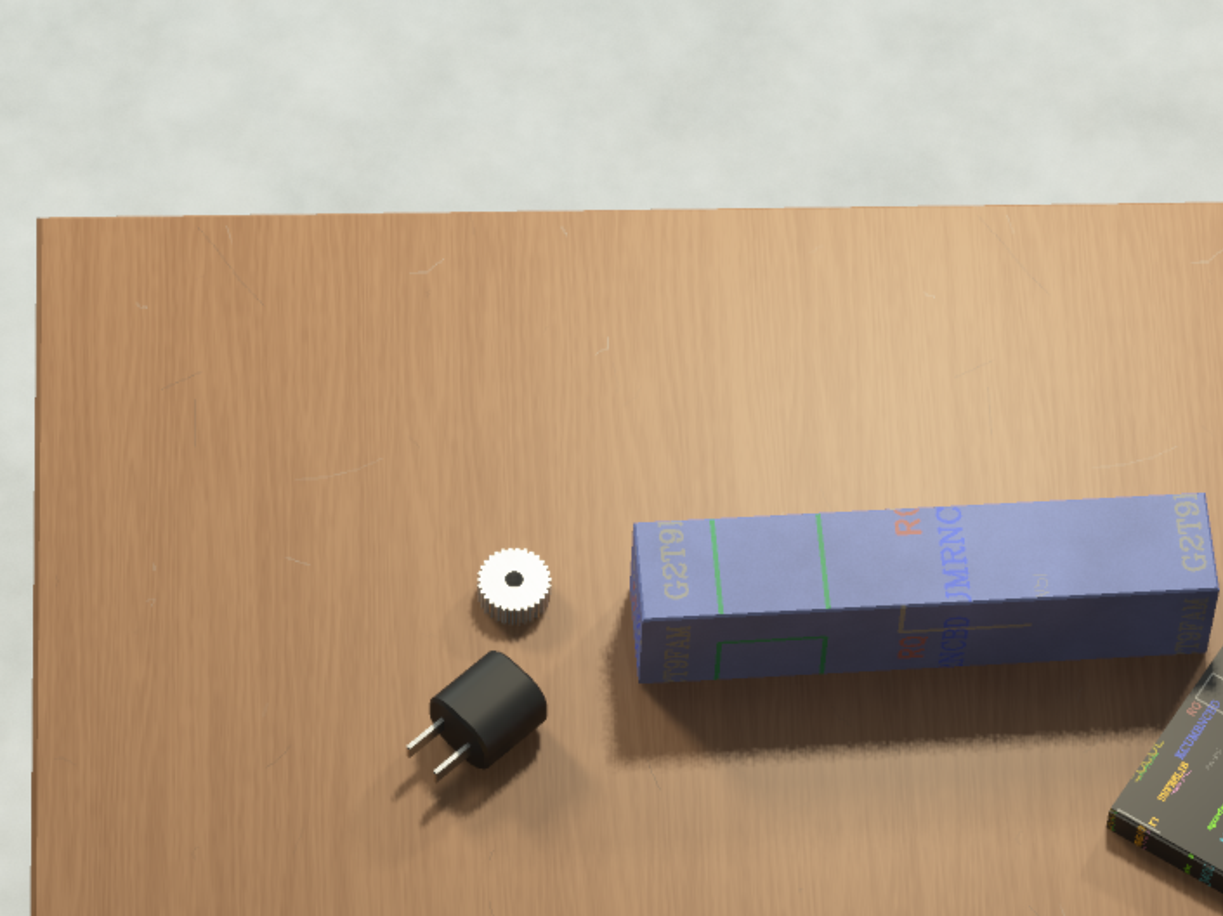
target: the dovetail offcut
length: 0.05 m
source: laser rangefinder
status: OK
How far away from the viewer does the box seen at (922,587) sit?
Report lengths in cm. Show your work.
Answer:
Physical size ~ 19.1 cm
Edge pixels: (632, 603), (1214, 572)
Size in the image = sqrt((1214 - 632)**2 + (603 - 572)**2) = 583 px
Focal length ~ 6730 px
Depth = focal length * physical size / size in the image = 6730 * 19.1 / 583 = 220.5 cm
